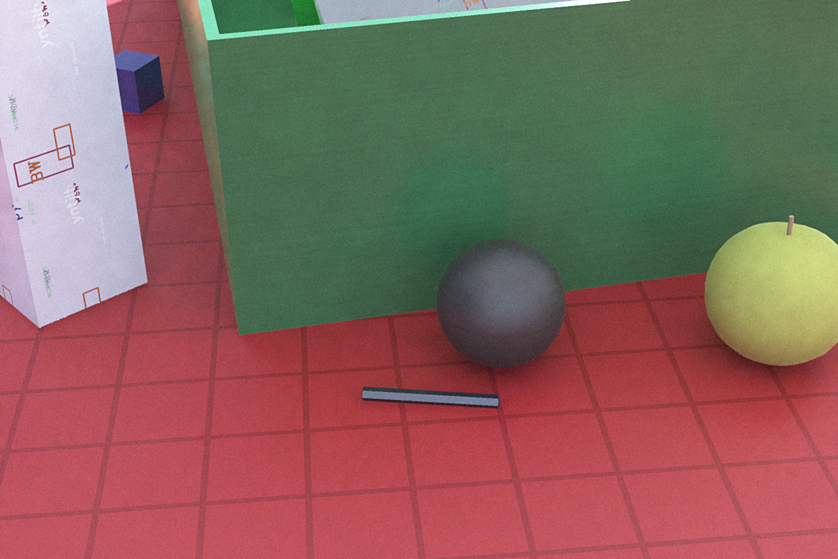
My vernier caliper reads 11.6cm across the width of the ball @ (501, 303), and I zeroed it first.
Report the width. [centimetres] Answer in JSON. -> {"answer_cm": 11.6}
